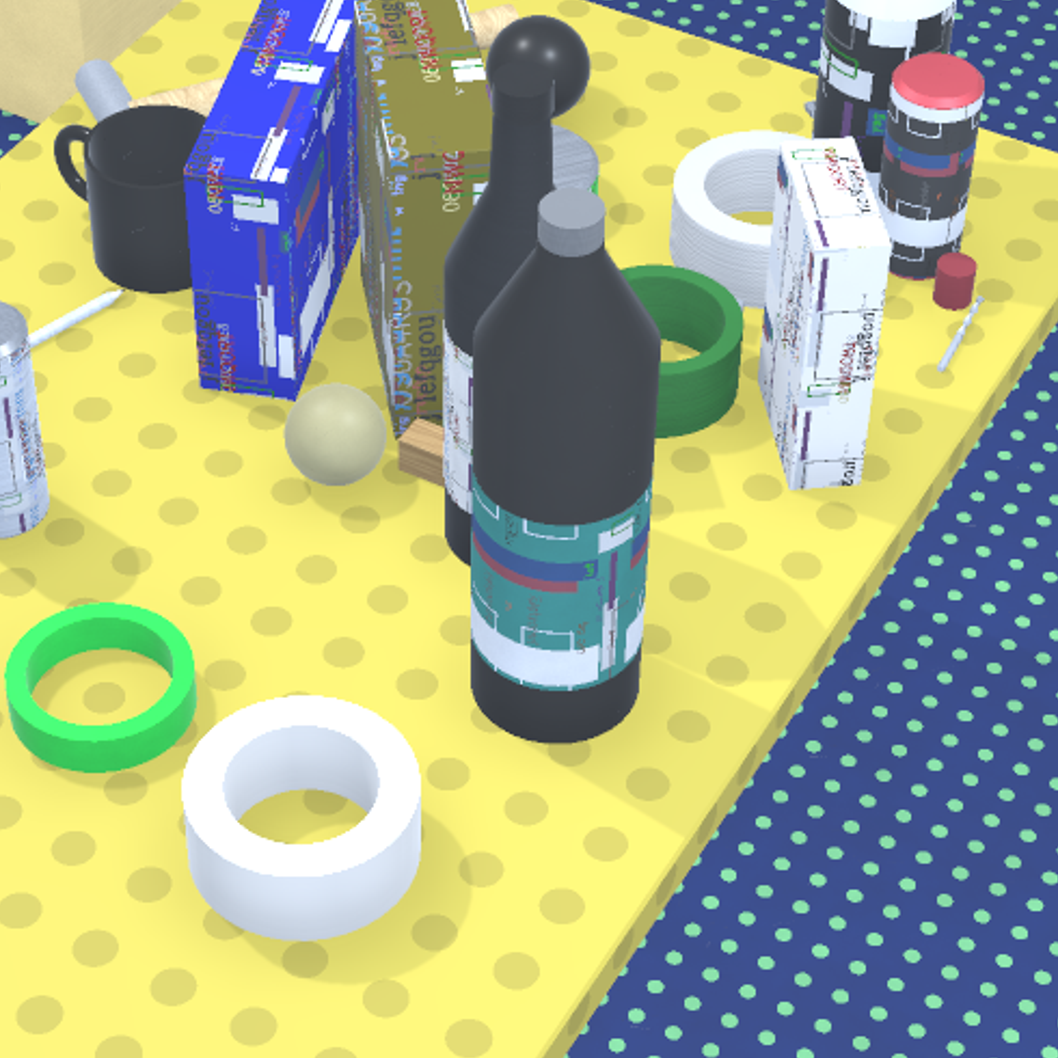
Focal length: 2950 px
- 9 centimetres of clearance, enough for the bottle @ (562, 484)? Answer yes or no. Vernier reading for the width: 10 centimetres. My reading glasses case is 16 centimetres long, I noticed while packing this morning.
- no
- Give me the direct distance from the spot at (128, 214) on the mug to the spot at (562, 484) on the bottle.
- 53 centimetres
